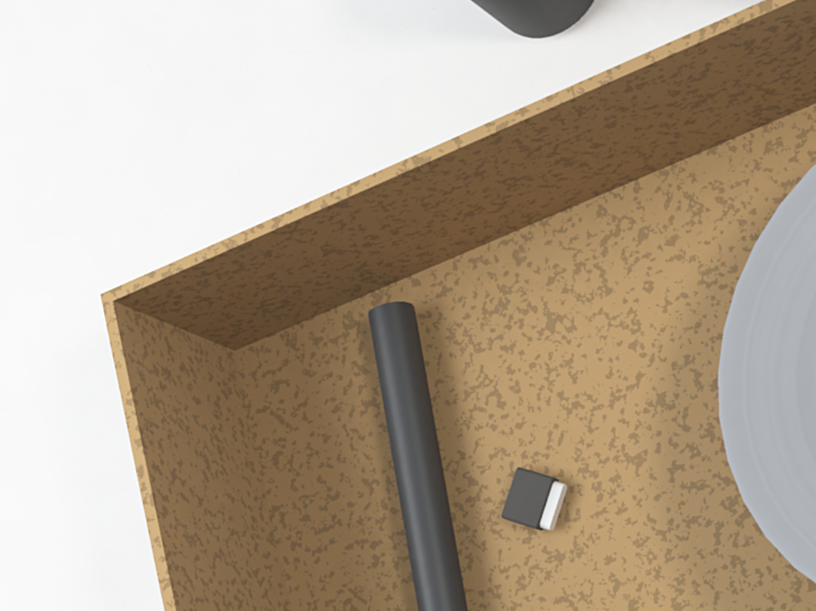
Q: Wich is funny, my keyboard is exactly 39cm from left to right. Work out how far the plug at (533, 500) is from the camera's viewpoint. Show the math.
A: Real size: about 2.8 cm
Opposite edges: (509, 492), (560, 508)
Size in the image = sqrt((560 - 509)^2 + (508 - 492)^2) = 53 px
Focal length: about 2540 px
Depth = focal length * real size / size in the image = 2540 * 2.8 / 53 = 134.2 cm
